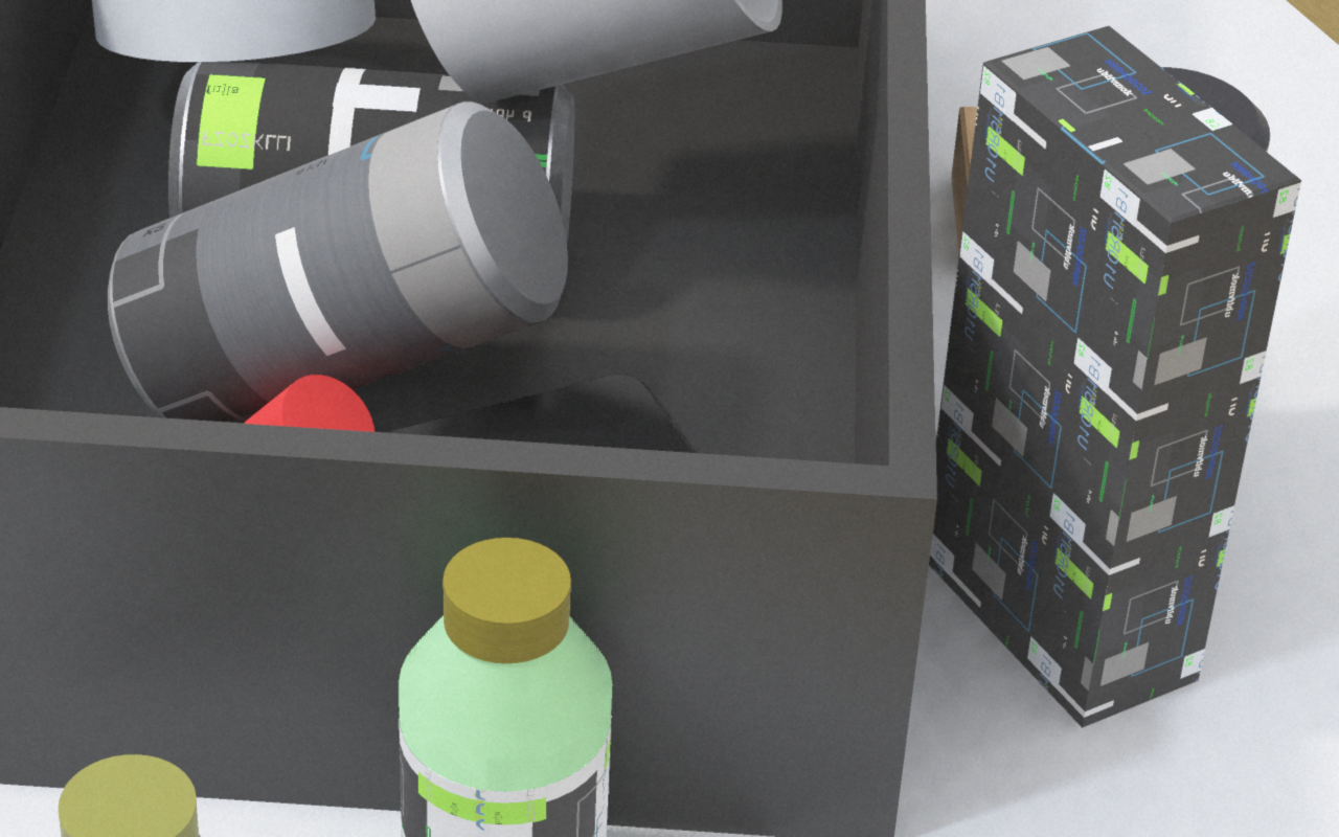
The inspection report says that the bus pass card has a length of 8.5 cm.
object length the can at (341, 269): 13.4 cm
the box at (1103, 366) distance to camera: 79.3 cm
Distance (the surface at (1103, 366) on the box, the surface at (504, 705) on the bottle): 18.2 cm
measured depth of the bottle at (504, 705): 73 cm
